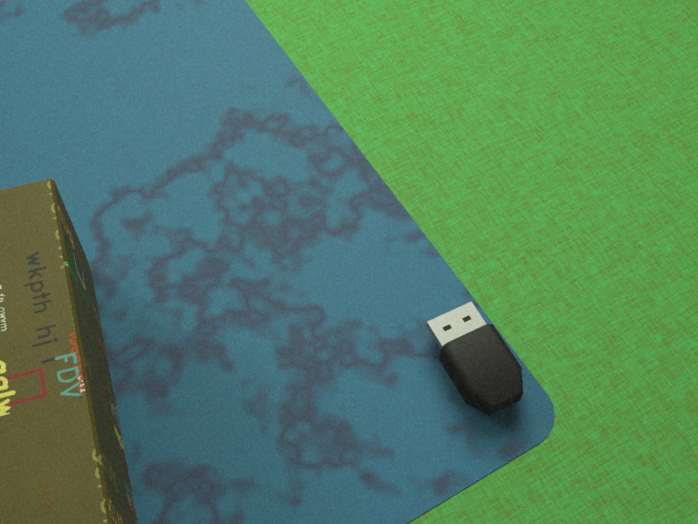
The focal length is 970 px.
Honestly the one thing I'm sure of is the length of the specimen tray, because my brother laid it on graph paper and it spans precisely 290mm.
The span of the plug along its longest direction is 30mm.
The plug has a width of 17mm.
